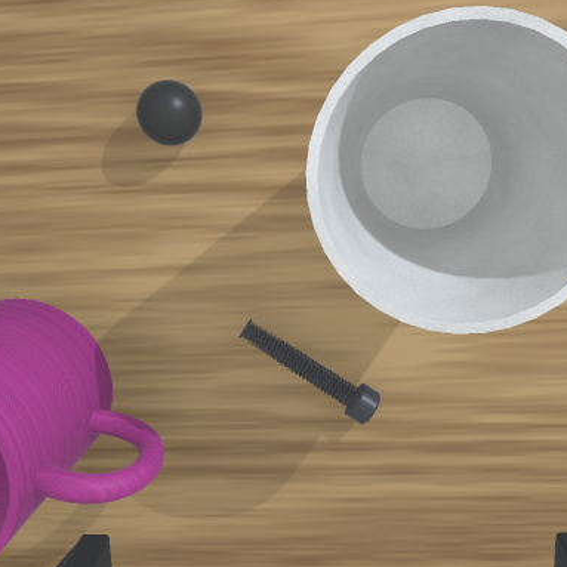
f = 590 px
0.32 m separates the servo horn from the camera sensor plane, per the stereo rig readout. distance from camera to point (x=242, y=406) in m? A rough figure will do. Roughly 0.27 m.
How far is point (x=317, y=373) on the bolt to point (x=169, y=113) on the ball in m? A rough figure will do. Roughly 0.12 m.
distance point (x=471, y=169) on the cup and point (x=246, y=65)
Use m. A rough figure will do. Roughly 0.1 m.
